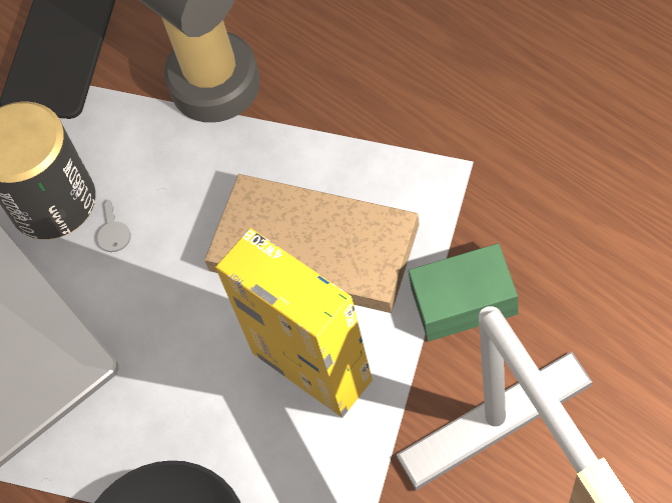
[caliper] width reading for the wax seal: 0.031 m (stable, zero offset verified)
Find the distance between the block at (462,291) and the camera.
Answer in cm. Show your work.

True size ≈ 7.8 cm
Endpoints: (417, 306), (511, 277)
Size in the image = √((511 − 417)² + (306 − 277)²) = 98 px
Focal length ≈ 1450 px
Depth = focal length × true size ÷ size in the image = 1450 × 7.8 ÷ 98 = 115.4 cm
